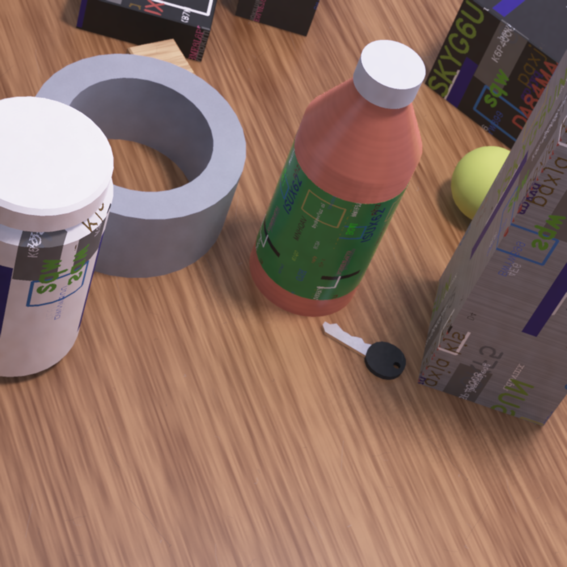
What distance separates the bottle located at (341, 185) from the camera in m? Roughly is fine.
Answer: about 0.71 m
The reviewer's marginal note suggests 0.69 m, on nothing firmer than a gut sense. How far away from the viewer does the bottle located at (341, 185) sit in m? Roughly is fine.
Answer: about 0.71 m
